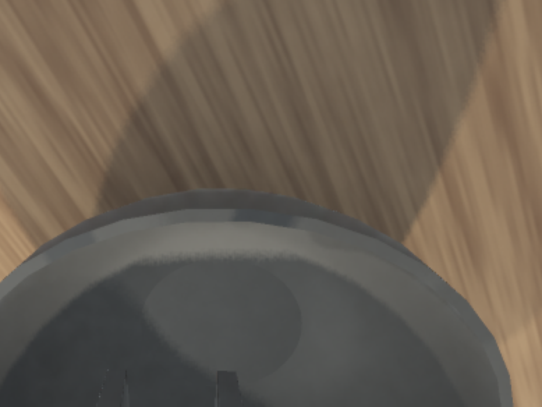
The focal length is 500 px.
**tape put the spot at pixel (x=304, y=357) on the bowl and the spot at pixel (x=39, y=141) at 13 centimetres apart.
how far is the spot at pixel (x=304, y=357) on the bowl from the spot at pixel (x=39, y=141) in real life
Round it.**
13 centimetres

